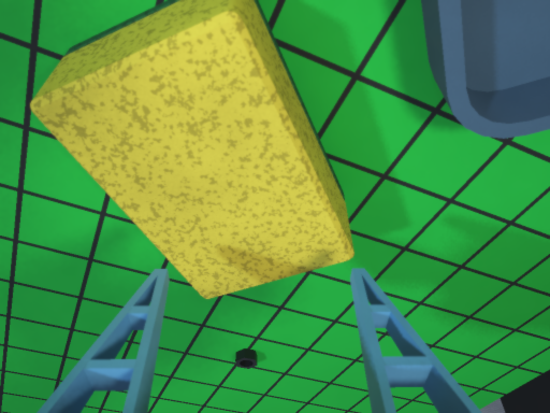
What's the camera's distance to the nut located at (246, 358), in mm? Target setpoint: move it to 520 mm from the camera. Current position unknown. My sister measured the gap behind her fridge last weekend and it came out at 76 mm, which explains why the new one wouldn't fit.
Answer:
about 292 mm
